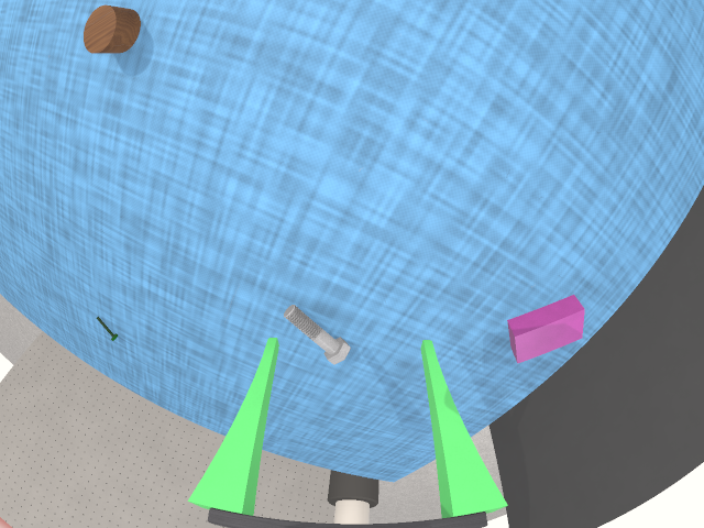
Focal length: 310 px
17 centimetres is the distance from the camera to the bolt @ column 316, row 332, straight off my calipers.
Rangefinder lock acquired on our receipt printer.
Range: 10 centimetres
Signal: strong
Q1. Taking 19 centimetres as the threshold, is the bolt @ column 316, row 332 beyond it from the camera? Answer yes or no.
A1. No

